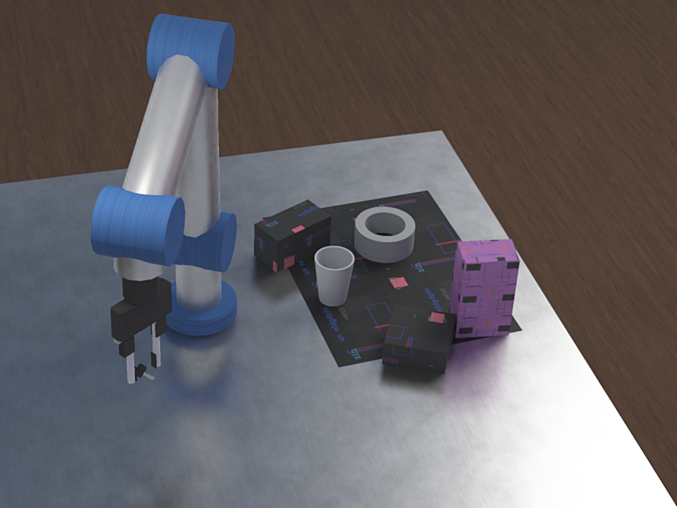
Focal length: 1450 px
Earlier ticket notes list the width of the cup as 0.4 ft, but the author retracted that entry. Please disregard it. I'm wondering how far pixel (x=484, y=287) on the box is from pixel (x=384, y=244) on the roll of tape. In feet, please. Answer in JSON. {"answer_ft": 0.9}
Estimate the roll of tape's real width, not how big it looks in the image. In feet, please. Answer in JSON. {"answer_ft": 0.4}
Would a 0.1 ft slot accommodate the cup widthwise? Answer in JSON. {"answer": false}
